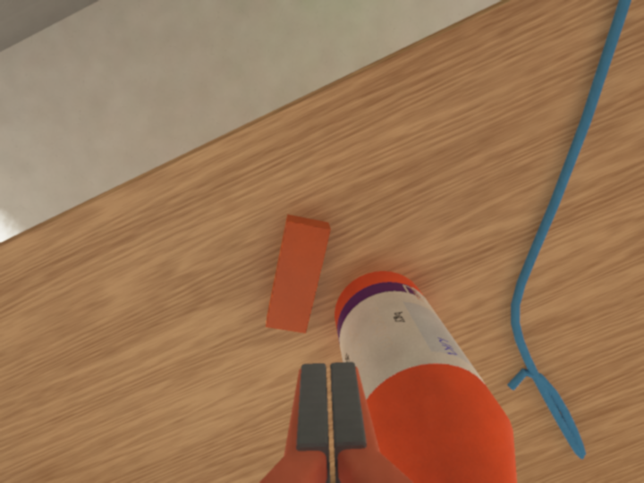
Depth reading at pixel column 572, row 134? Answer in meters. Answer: Approximately 0.207 metres.
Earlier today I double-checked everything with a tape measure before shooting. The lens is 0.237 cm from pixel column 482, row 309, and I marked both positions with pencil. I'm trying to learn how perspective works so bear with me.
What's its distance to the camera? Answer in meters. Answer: It looks closer to 0.237 metres, so I'd double-check that 0.237 cm.
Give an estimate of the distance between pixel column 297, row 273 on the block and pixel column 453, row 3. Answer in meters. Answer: Approximately 0.874 metres.
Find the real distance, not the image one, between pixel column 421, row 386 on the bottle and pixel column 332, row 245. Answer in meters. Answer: Approximately 0.1 metres.
